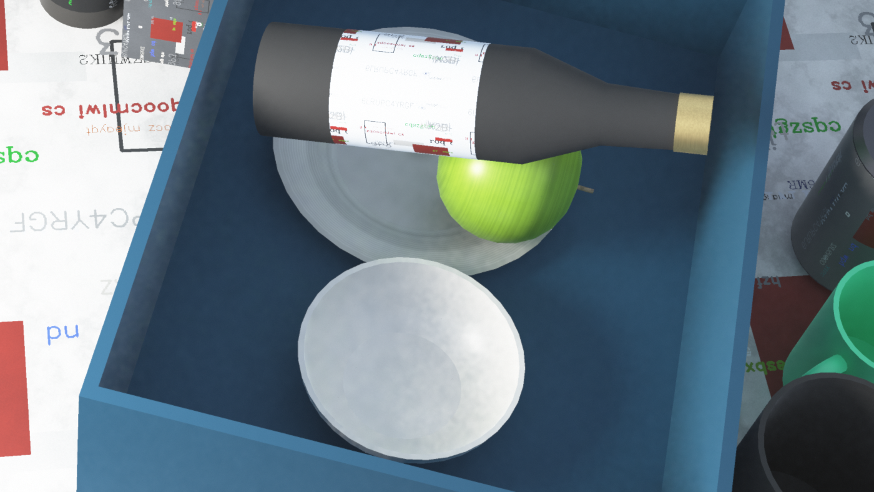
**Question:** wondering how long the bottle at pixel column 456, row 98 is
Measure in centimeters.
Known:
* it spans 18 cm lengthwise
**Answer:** The overall length of the bottle at pixel column 456, row 98 works out to 18 cm.

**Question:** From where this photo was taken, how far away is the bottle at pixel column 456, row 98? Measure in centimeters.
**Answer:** The bottle at pixel column 456, row 98 has a depth from the camera of 71.8 cm.

